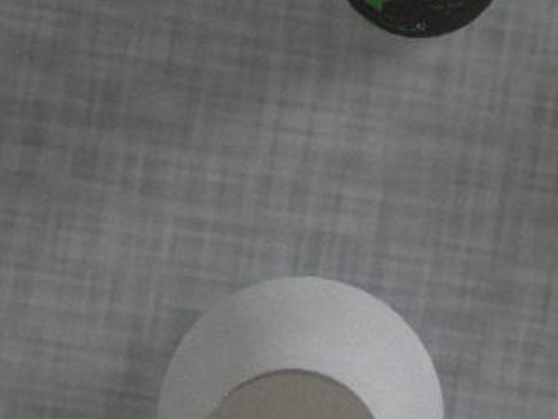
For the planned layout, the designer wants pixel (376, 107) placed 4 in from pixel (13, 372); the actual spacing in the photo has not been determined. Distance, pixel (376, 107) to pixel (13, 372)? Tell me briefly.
Straight line: 5 in.
